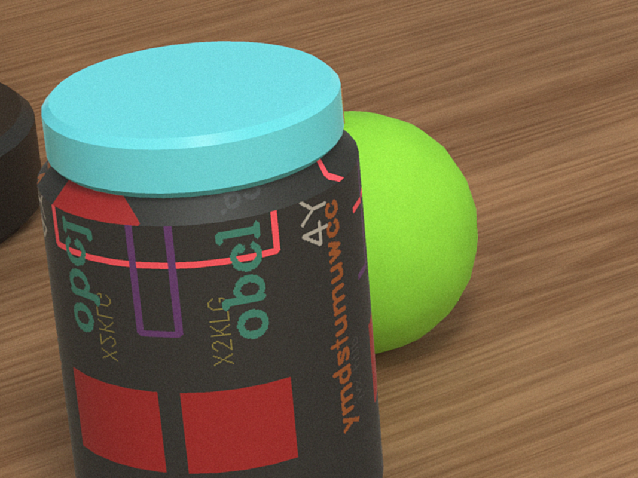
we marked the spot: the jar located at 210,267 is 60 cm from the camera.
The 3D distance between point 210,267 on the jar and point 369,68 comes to 39.2 cm.
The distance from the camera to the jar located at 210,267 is 60 cm.
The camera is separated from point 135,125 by 60.3 cm.
